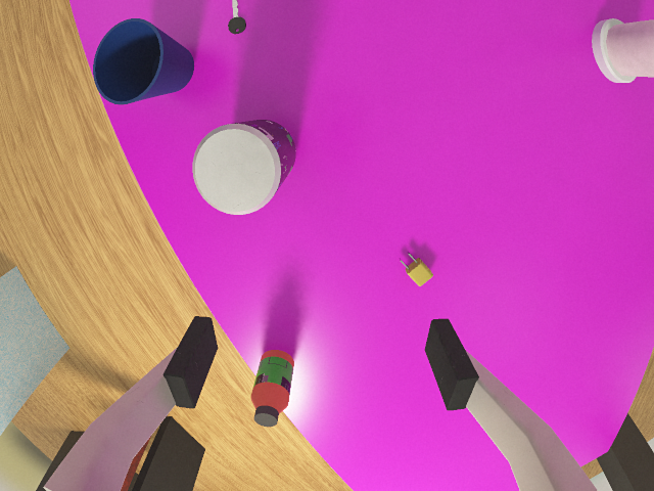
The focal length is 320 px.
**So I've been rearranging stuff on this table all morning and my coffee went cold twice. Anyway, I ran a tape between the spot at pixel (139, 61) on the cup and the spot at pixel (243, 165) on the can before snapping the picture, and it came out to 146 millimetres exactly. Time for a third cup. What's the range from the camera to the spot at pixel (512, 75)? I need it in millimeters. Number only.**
218

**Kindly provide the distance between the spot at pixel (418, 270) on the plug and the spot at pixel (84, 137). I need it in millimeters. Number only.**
963

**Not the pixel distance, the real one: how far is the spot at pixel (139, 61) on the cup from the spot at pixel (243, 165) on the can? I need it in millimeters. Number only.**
146

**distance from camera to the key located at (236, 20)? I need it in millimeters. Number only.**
207

